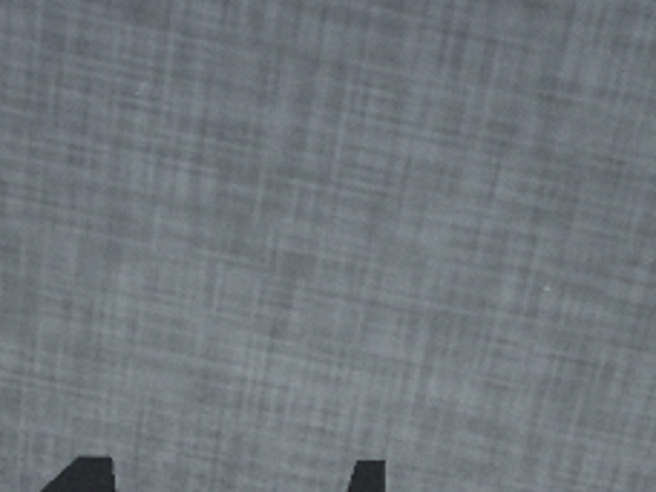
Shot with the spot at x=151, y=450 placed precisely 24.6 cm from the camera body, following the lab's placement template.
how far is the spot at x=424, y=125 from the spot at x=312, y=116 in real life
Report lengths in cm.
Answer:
2.8 cm
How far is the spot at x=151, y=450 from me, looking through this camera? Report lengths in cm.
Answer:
24.6 cm
